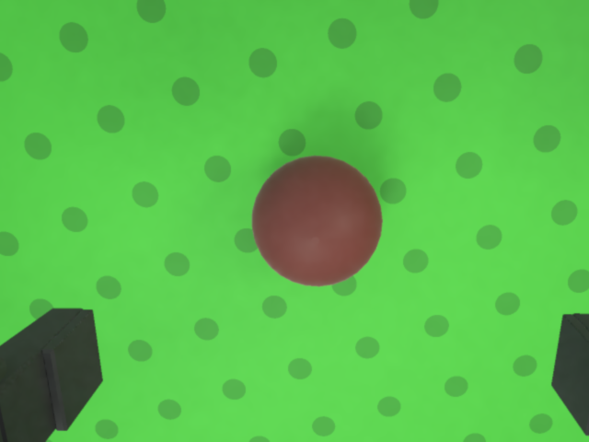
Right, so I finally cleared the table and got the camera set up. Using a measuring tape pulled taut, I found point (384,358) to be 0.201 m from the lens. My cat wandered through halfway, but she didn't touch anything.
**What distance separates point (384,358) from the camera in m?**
0.201 m

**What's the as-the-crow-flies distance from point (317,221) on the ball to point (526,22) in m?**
approx. 0.101 m

